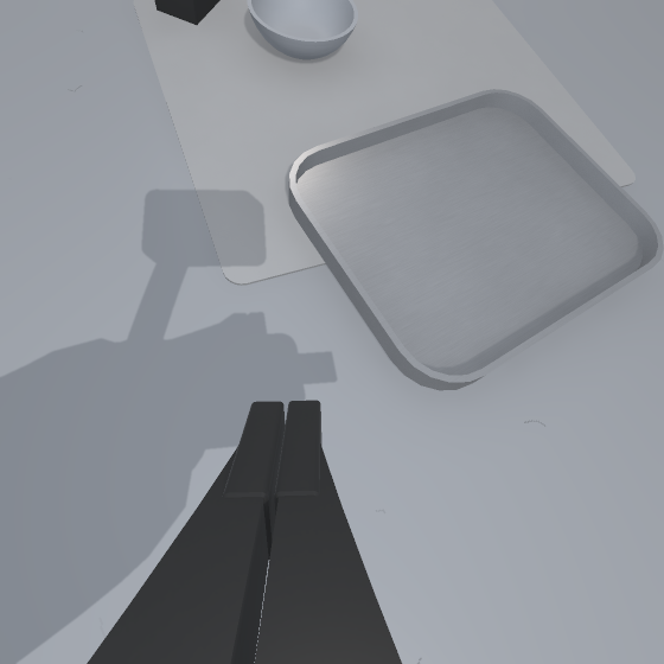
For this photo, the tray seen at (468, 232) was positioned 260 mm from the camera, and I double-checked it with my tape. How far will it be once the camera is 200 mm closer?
60 mm
